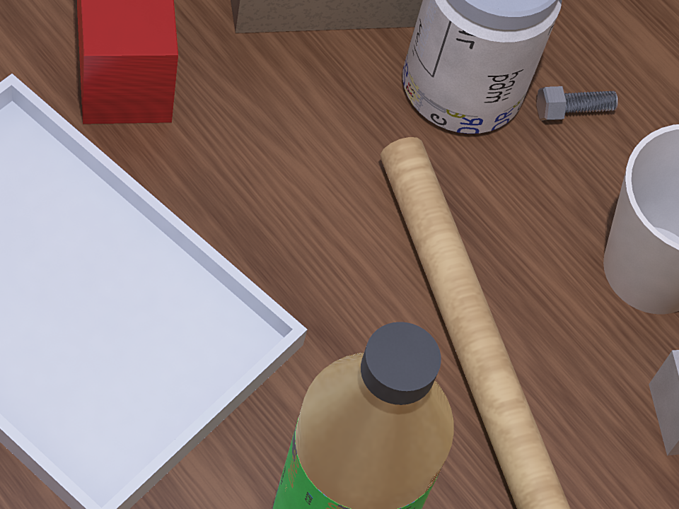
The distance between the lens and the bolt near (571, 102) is 98.9 cm.
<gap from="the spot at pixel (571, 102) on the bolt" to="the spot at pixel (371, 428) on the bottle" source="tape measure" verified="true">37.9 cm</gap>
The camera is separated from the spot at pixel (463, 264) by 97.1 cm.
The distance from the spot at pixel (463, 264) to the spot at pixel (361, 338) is 7.1 cm.
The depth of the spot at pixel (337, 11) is 105.5 cm.
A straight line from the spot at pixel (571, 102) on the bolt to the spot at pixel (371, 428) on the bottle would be 37.9 cm long.
